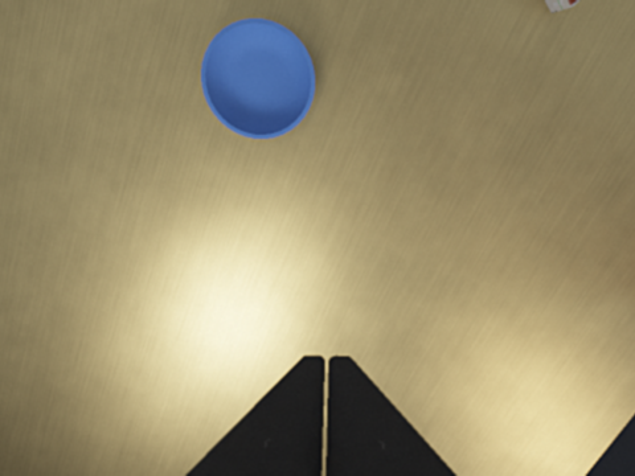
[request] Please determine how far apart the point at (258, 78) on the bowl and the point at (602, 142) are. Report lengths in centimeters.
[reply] 26.7
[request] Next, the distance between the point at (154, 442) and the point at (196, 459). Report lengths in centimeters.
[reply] 4.5
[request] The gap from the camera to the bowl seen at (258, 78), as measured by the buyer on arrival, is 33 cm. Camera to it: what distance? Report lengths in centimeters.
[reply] 33
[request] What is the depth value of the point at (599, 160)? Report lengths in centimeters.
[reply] 33.9
